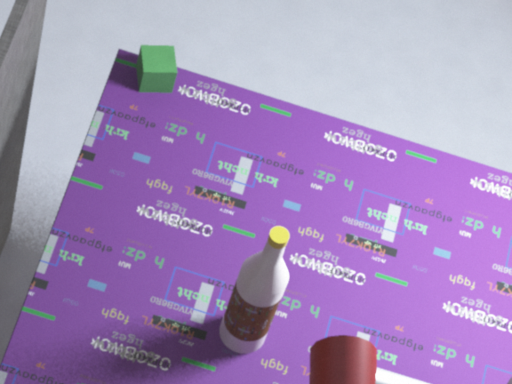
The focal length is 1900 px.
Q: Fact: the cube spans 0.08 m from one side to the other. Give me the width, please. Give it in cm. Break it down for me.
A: Real size: about 8.0 cm, as given
Answer: 8.0 cm
